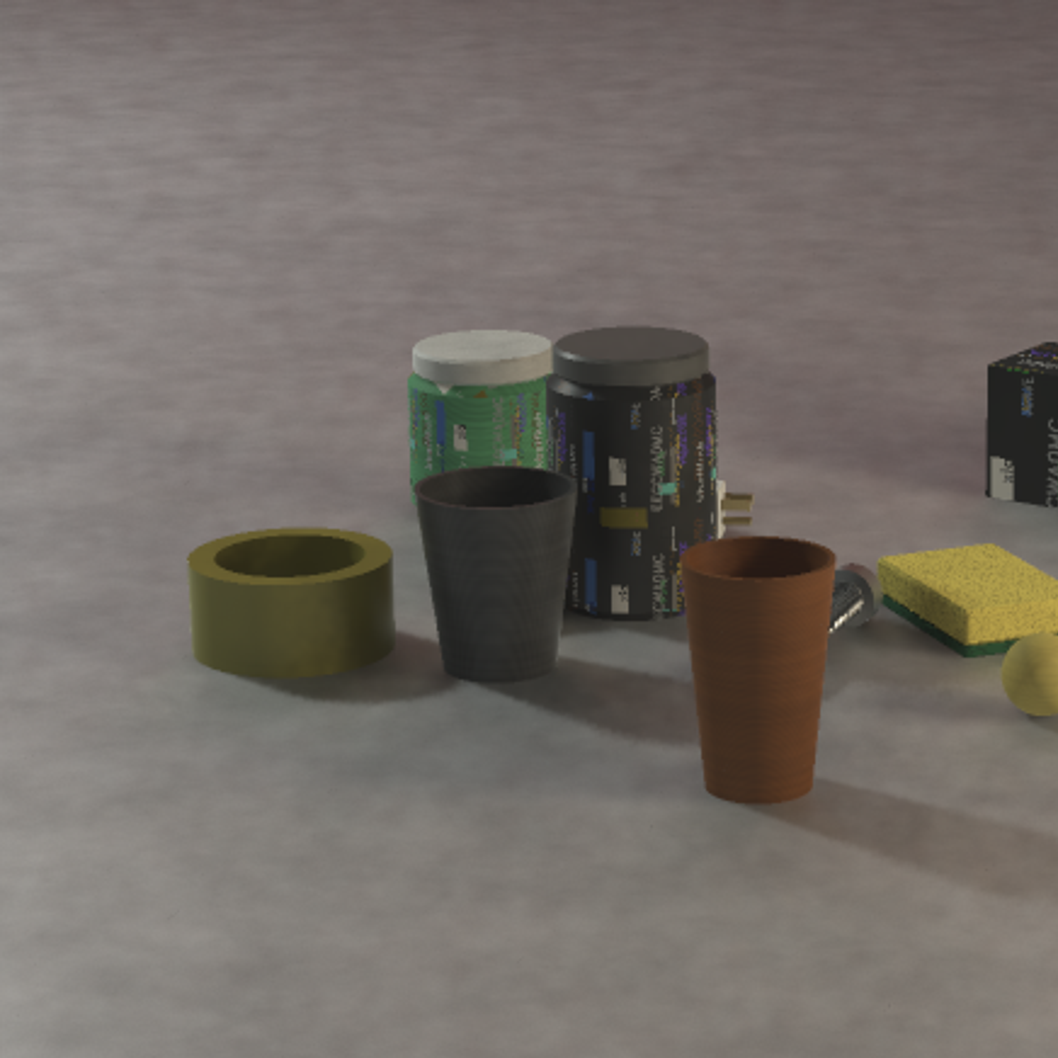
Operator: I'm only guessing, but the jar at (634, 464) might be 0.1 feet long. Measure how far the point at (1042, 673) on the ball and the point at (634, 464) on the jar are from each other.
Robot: 0.9 feet
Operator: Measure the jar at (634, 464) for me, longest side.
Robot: 0.5 feet
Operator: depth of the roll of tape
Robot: 5.7 feet
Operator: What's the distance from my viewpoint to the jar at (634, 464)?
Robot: 5.9 feet
